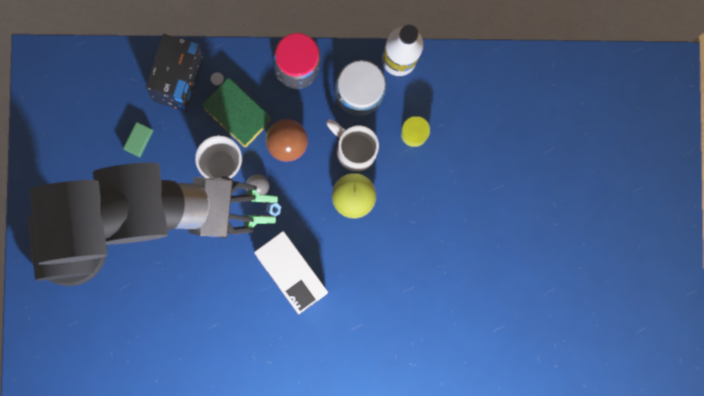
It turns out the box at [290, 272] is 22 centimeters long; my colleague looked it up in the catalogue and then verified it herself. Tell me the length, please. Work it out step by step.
Real size = 22.0 cm (as stated)
No estimate is needed, so the answer is 22.0 cm.
